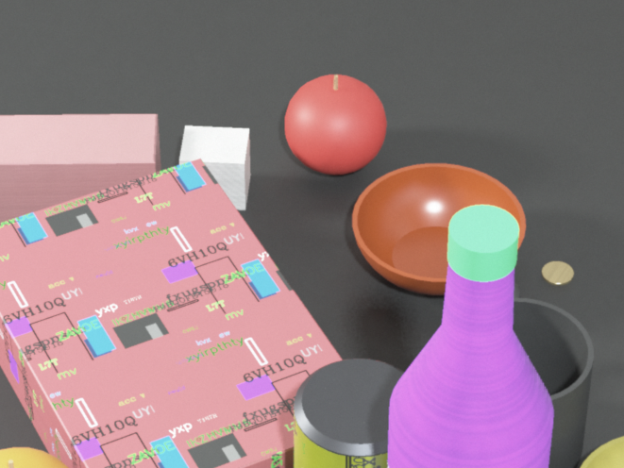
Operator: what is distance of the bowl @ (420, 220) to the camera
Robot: 140.7 centimeters.
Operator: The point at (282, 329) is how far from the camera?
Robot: 127.1 centimeters.
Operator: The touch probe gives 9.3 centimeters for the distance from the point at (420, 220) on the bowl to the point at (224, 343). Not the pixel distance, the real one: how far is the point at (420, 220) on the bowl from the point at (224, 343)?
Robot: 9.3 centimeters.
